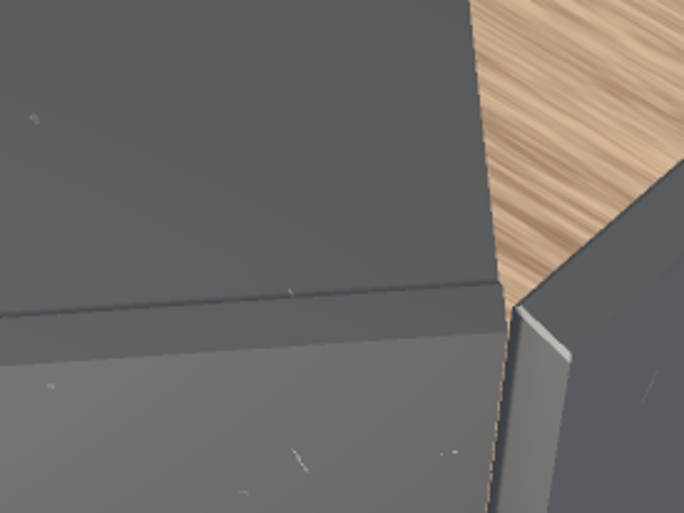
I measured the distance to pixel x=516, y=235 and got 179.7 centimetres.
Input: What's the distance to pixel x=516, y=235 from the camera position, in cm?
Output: That's 179.7 centimetres.
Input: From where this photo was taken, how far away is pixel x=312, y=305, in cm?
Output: 99.6 centimetres.
